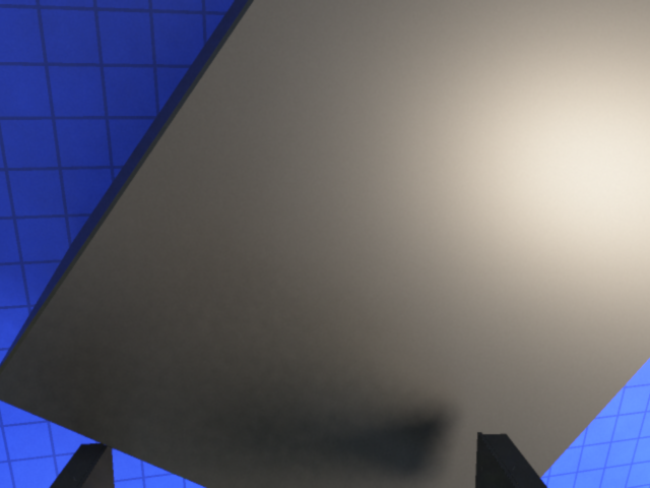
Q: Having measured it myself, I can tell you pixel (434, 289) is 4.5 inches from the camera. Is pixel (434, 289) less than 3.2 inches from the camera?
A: no
